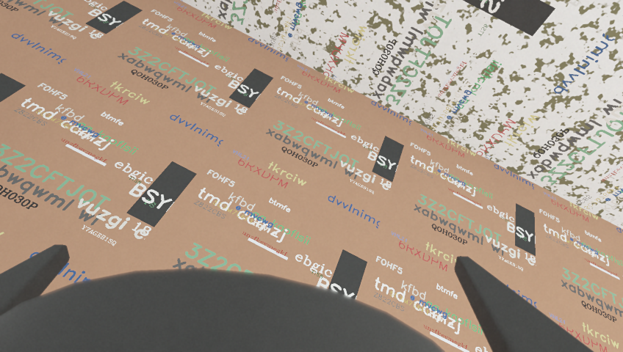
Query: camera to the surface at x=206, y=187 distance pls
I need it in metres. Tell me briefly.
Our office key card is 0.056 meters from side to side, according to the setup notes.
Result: 0.373 meters.
